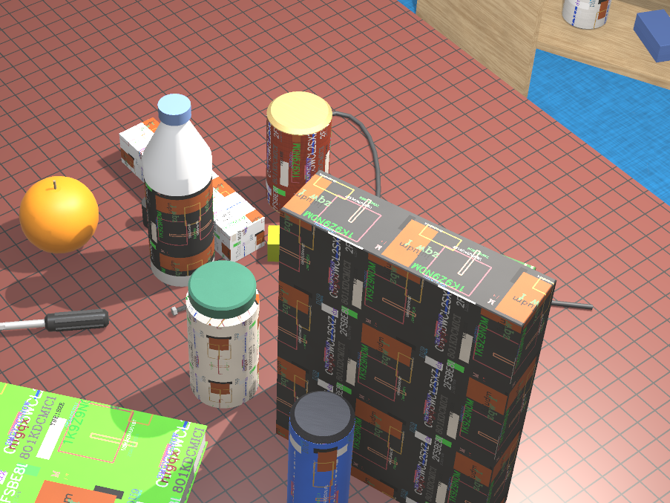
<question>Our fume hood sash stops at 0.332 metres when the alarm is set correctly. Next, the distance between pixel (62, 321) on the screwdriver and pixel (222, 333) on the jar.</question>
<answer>0.207 metres</answer>
